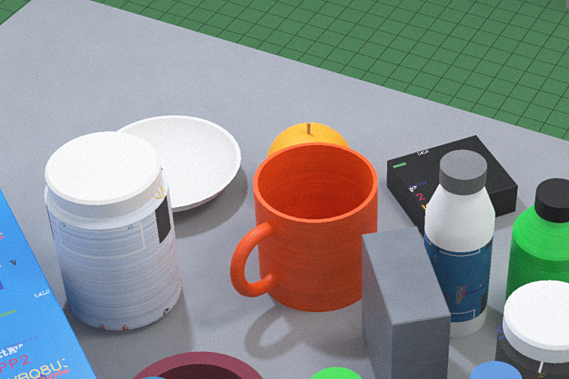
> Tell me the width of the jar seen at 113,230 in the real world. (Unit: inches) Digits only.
3.1
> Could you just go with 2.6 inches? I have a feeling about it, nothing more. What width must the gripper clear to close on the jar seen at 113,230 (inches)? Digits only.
3.1
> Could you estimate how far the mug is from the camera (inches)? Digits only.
35.6
